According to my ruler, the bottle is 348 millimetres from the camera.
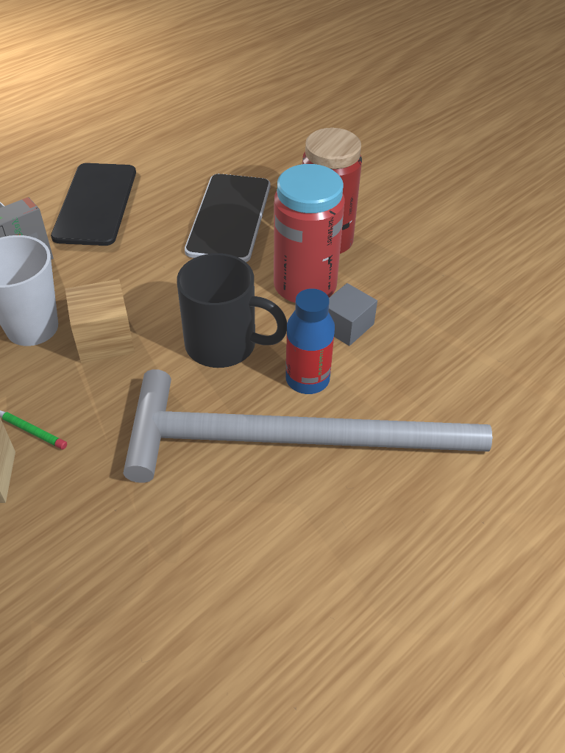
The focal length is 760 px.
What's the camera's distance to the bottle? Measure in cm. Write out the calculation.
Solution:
Depth ≈ 34.8 cm (as stated)
So the depth is 34.8 cm.
